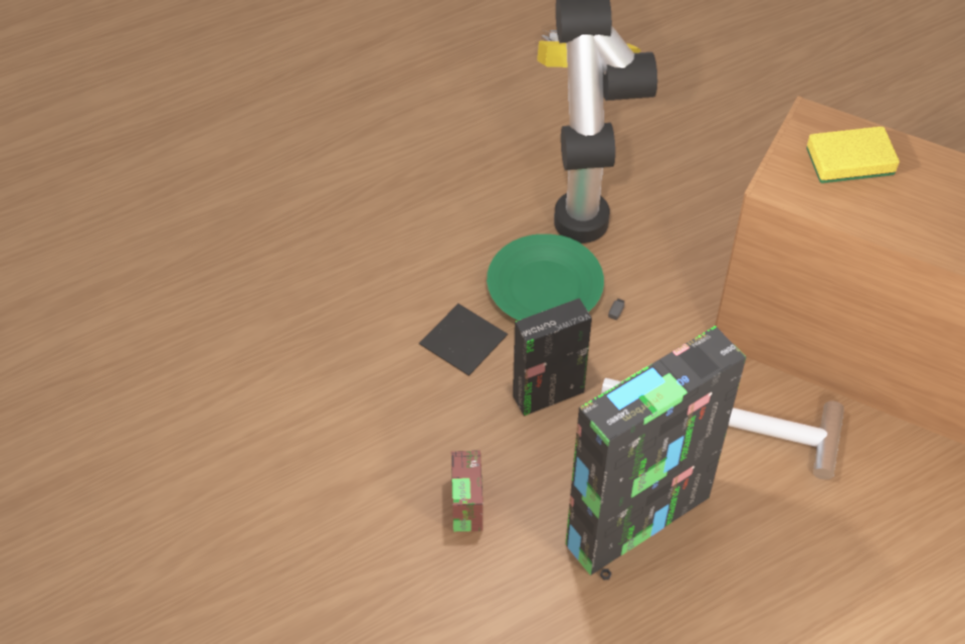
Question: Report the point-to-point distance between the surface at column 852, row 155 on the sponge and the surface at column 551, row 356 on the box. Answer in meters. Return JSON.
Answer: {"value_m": 0.46}

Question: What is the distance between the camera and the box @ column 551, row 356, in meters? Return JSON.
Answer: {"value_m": 1.81}

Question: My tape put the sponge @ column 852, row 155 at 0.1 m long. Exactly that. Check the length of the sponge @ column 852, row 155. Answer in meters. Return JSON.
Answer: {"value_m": 0.1}

